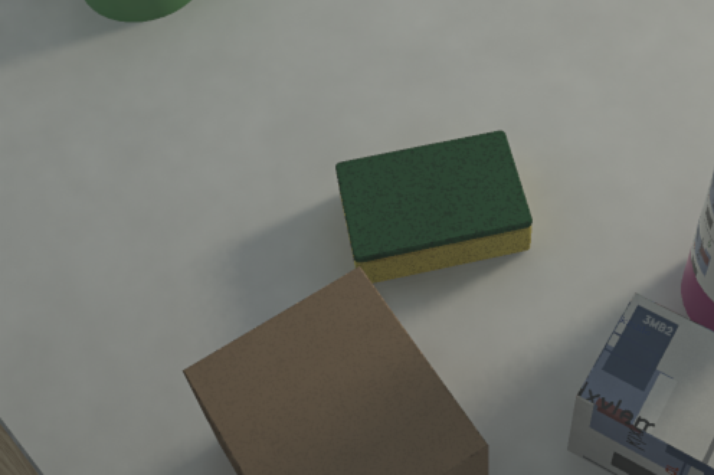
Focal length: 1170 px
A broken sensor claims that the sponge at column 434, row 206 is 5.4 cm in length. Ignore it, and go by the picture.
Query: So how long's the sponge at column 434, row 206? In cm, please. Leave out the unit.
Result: 10.2
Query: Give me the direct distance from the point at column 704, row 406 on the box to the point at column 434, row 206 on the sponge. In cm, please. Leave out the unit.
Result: 19.5
